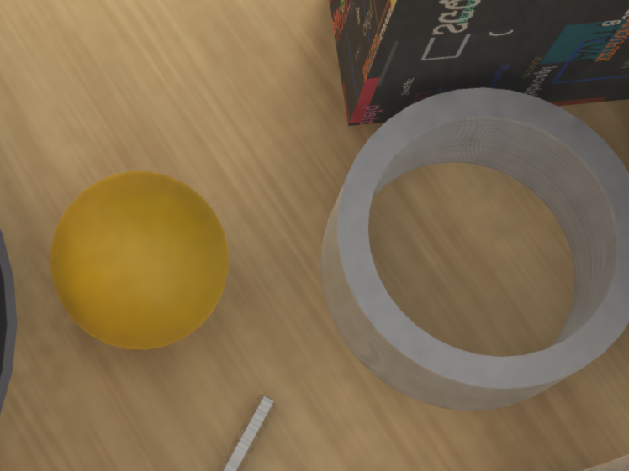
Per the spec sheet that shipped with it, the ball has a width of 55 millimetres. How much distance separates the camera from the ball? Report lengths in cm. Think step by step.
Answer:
Actual size = 5.5 cm, as given
Endpoints: (50, 260), (227, 260)
Size in pixels = 227 - 50 = 177 px
Focal length ≈ 1420 px
Depth = focal length * actual size / size in pixels = 1420 * 5.5 / 177 = 44.1 cm
